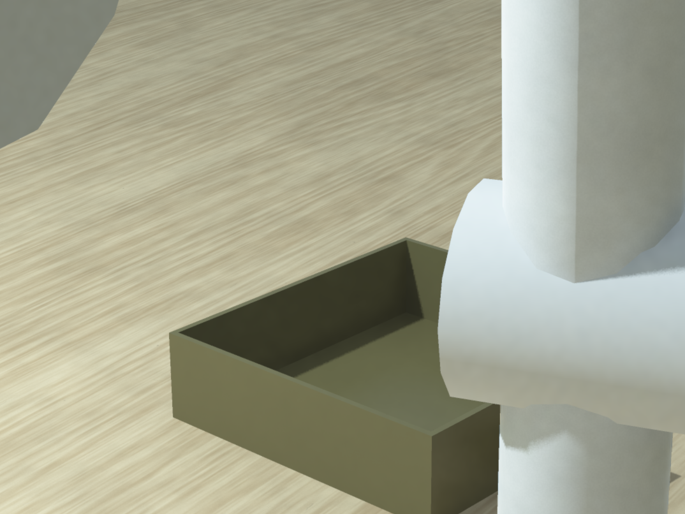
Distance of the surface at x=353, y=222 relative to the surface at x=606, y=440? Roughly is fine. Close to 0.7m.
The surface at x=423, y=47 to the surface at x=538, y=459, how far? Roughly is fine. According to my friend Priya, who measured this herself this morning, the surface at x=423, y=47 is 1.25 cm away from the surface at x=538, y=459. I think there's been a mix-up: it looks like 1.25m, not 1.25 cm.
